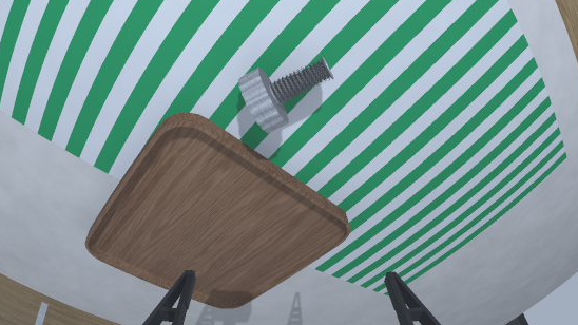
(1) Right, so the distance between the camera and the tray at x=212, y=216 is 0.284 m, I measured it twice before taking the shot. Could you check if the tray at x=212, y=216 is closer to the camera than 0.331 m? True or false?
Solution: true
